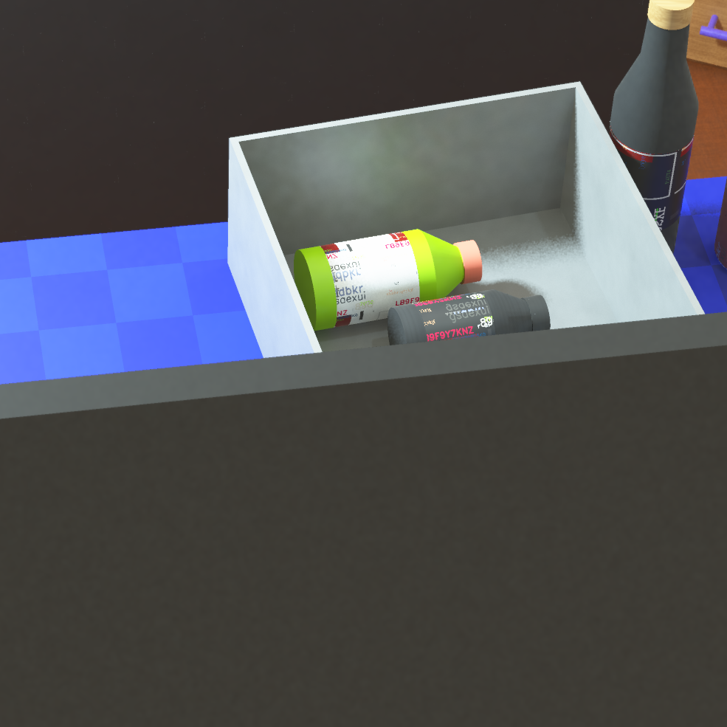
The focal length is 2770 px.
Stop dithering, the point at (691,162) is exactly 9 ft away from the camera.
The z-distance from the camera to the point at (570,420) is 3 ft.
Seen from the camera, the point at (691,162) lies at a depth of 9 ft.
